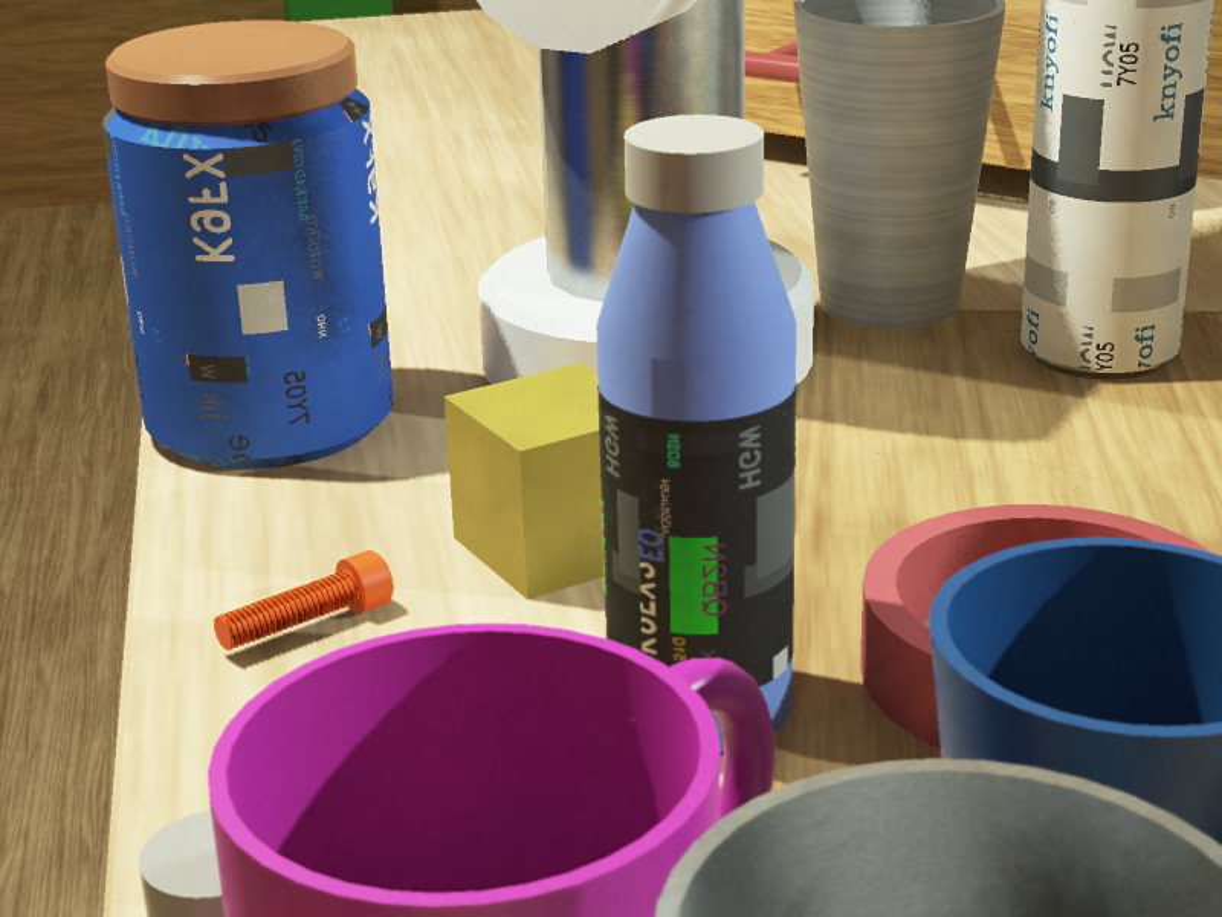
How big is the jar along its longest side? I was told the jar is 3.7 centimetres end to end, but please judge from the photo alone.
14 centimetres.
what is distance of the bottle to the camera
43.8 centimetres.
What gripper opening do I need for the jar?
7.9 centimetres.
